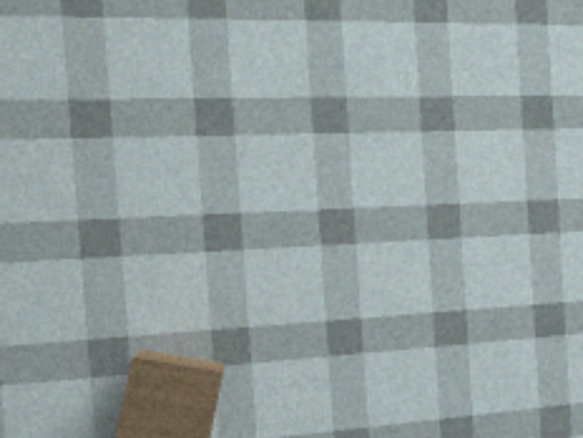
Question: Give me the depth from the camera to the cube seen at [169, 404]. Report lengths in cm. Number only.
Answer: 19.3

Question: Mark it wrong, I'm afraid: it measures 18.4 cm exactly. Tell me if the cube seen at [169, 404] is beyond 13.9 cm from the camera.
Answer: yes

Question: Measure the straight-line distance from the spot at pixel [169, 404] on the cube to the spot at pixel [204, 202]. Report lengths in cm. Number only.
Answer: 5.1

